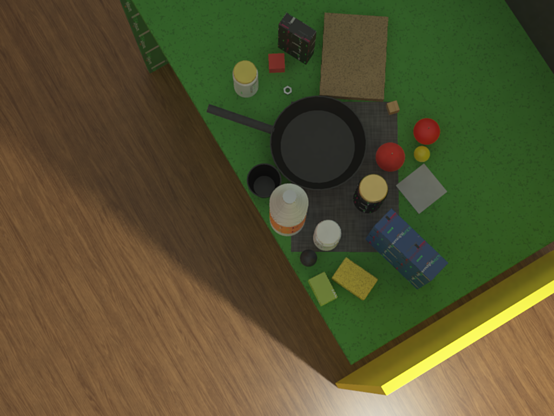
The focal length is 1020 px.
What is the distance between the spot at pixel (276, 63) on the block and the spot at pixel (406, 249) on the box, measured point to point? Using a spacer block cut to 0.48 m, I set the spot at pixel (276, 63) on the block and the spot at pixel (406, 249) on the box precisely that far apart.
0.48 m
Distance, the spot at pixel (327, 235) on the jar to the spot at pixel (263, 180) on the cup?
0.19 m
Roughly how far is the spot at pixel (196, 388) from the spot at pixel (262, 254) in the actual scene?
0.39 m
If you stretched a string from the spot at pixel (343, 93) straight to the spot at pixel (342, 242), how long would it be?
0.3 m
